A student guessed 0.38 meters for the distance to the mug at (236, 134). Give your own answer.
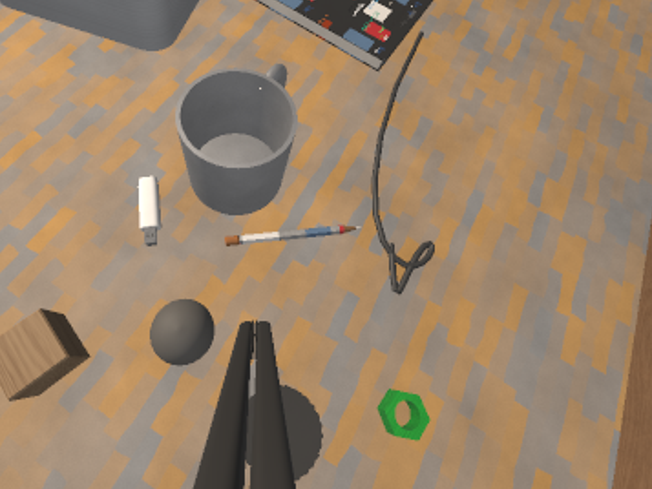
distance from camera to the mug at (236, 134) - 0.29 meters
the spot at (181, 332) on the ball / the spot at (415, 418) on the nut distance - 0.16 meters
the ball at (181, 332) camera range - 0.2 meters
